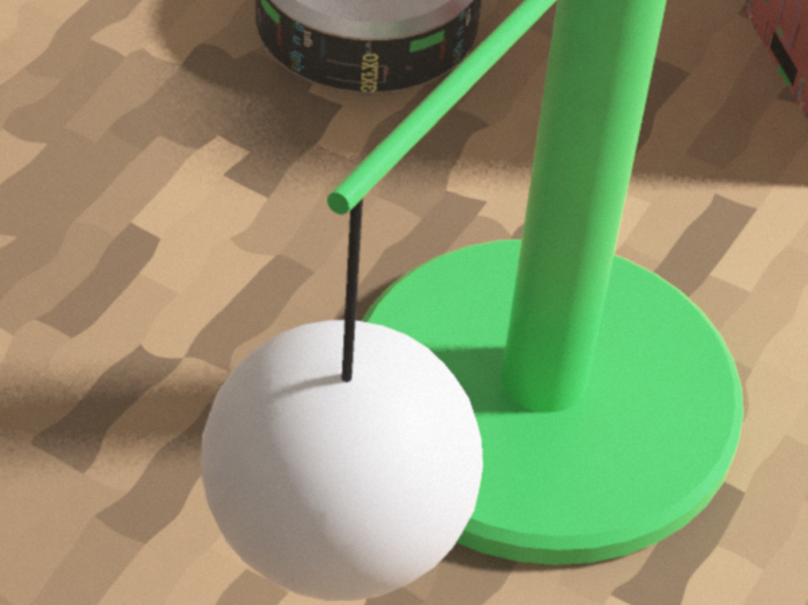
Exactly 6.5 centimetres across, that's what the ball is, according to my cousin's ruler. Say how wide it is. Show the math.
Actual size ~ 6.5 cm (as stated)
No estimate is needed, so the answer is 6.5 cm.
